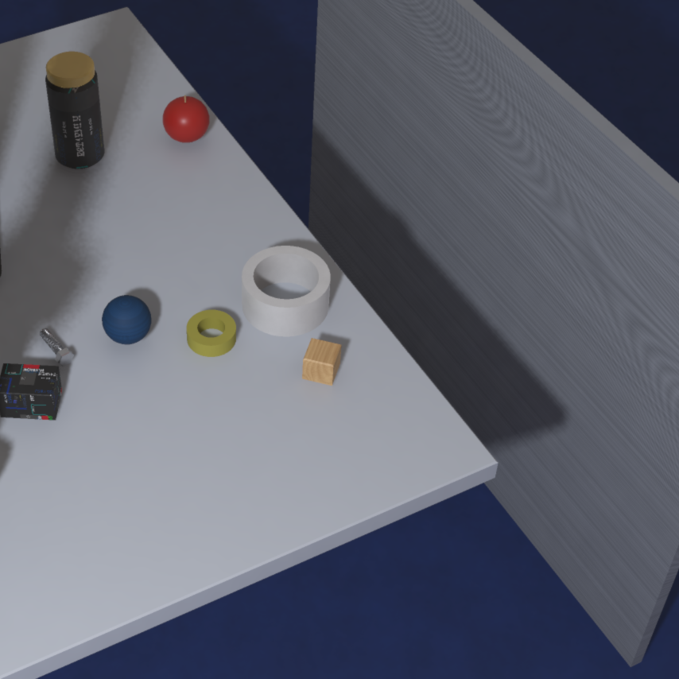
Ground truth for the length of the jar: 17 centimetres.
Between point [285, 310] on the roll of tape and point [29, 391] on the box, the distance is 34 centimetres.
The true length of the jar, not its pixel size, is 17 centimetres.
